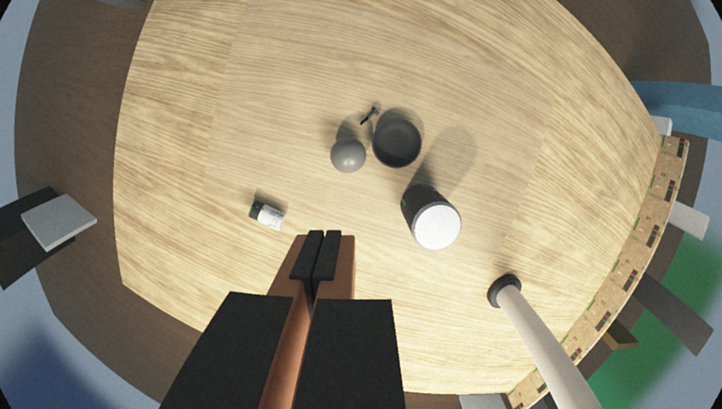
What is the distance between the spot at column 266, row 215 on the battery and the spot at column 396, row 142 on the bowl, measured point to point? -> That's roughly 25 cm.
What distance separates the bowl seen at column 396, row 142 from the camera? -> Maybe 40.2 cm.
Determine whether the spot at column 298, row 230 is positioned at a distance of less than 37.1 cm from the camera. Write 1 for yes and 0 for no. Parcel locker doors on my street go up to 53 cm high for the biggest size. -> 0
